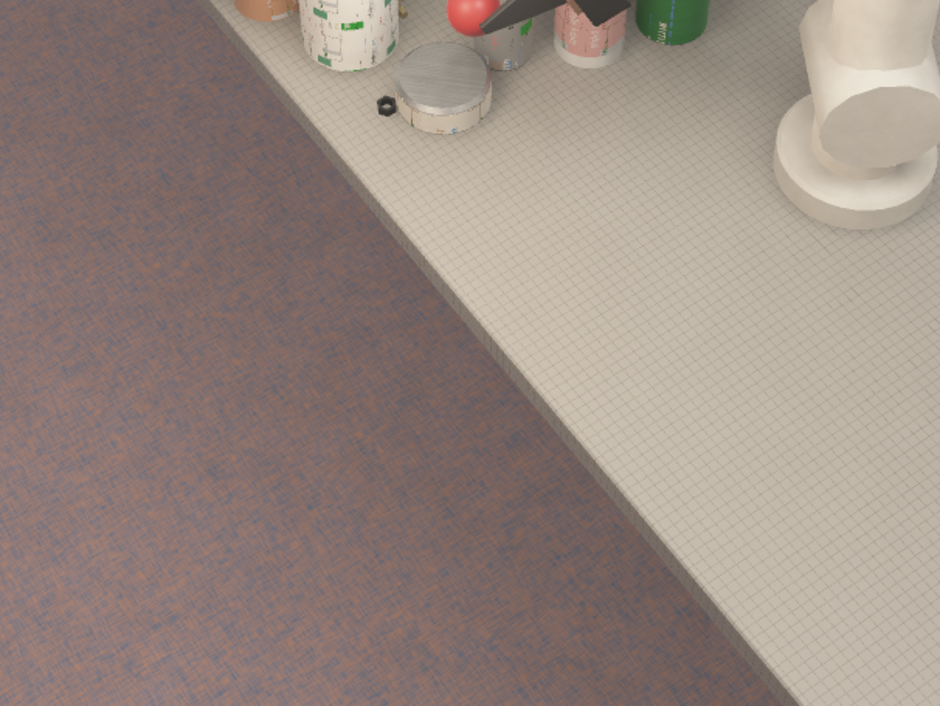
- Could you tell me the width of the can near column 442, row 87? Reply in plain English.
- I'd estimate 8 centimeters.
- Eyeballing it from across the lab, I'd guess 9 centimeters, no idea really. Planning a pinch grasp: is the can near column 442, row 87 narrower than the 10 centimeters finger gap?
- Yes
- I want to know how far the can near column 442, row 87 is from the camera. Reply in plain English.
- Around 178 centimeters.
